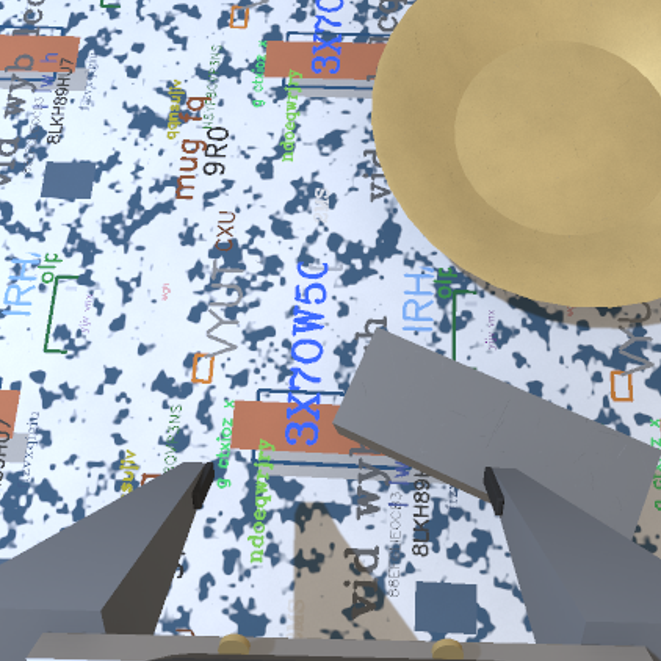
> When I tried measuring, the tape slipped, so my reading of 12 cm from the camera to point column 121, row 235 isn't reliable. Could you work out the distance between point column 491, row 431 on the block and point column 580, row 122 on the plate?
approximately 14.8 cm
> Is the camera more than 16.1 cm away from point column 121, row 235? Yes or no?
yes
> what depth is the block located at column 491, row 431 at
approximately 15.7 cm
